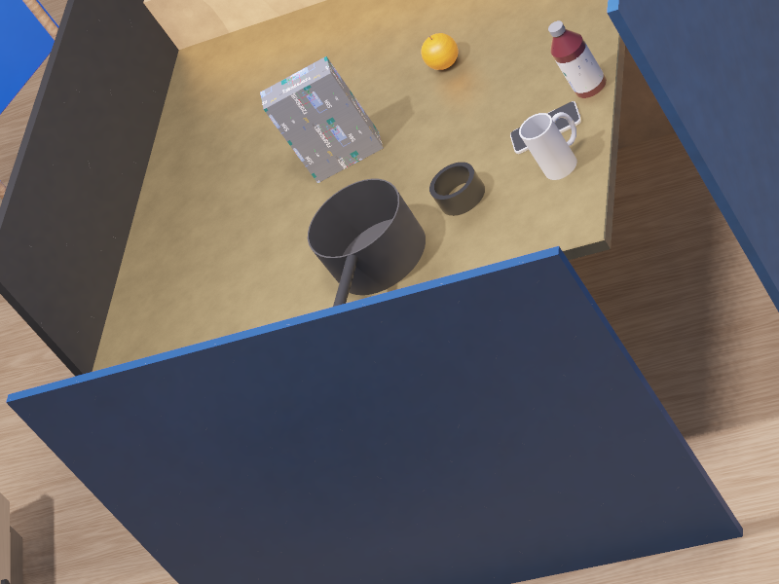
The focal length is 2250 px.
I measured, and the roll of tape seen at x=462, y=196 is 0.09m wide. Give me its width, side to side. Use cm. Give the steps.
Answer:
True span = 9.0 cm (your figure)
Answer: 9.0 cm
